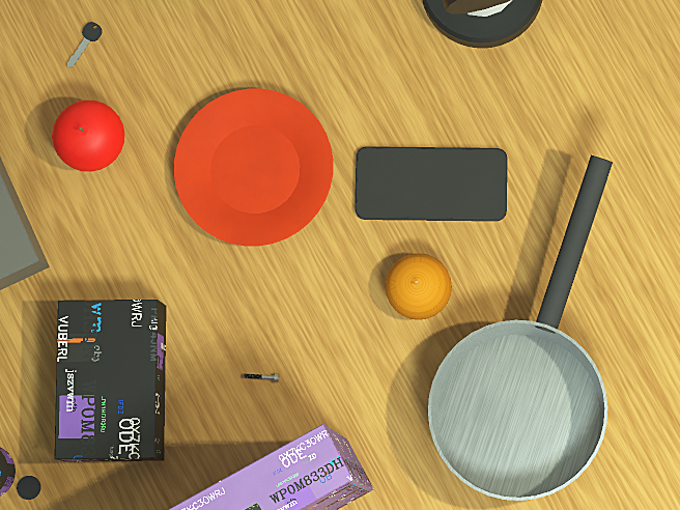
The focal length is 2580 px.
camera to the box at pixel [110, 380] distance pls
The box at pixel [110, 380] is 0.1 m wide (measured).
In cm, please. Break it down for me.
Physical span = 10.0 cm (your figure)
Endpoints: (56, 380), (164, 380)
Apparent span = 164 - 56 = 108 px
Depth = focal length × physical span / apparent span = 2580 × 10.0 / 108 = 238.9 cm
